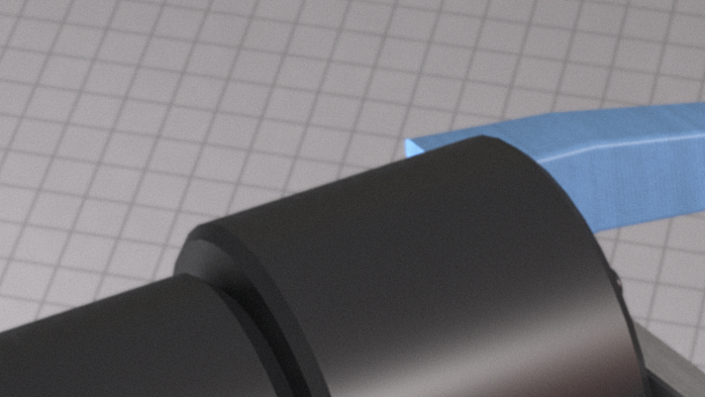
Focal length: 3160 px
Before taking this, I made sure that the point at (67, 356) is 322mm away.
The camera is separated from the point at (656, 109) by 392mm.
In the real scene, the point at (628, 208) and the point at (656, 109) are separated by 13mm, point to point.
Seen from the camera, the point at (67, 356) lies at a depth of 322mm.
